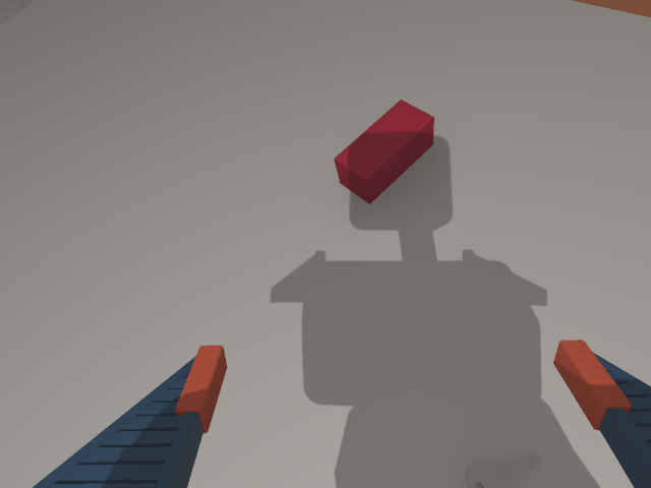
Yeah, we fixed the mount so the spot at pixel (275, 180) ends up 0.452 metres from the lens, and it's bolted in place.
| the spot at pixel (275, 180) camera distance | 0.452 metres |
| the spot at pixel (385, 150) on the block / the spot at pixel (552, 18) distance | 0.286 metres |
